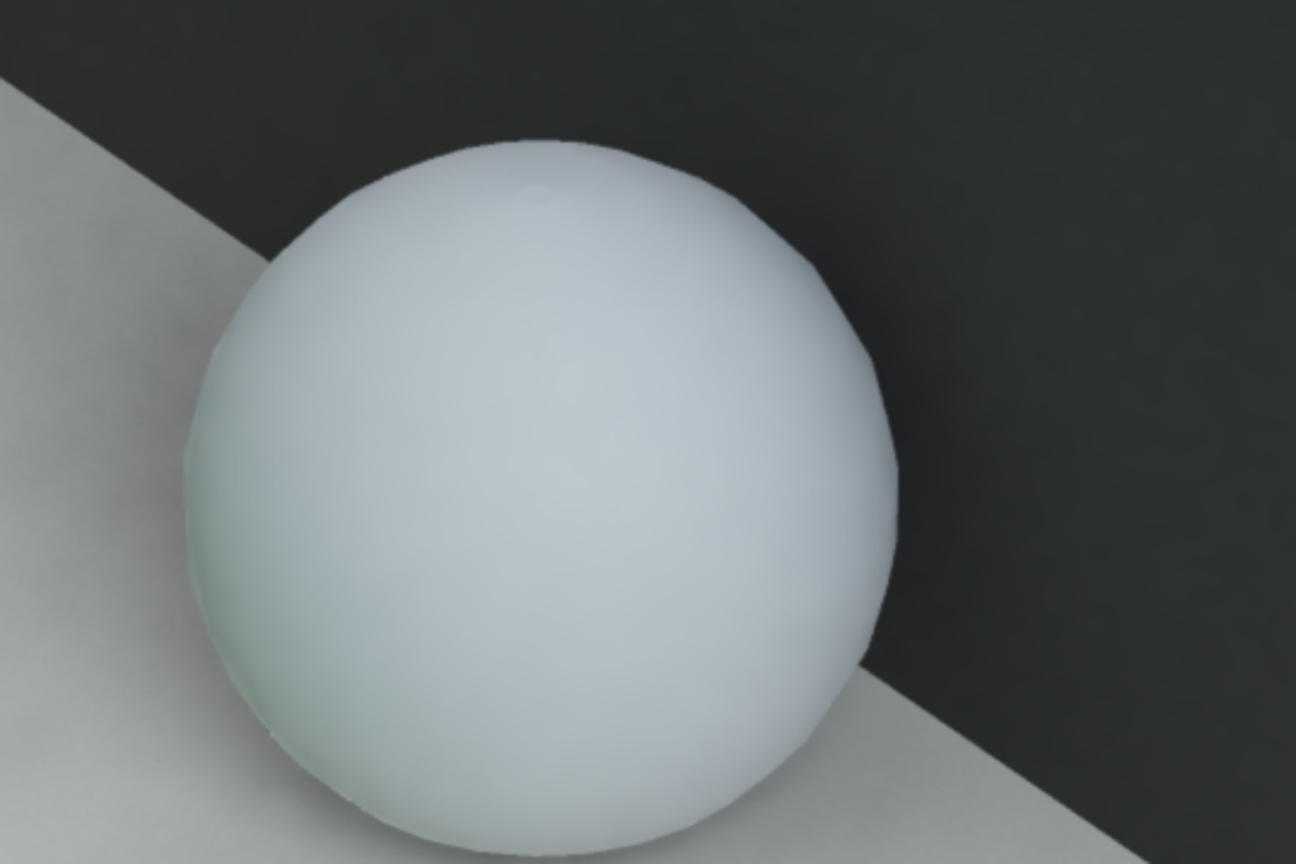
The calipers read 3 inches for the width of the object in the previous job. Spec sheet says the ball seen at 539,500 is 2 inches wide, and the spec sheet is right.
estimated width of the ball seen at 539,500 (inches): 2
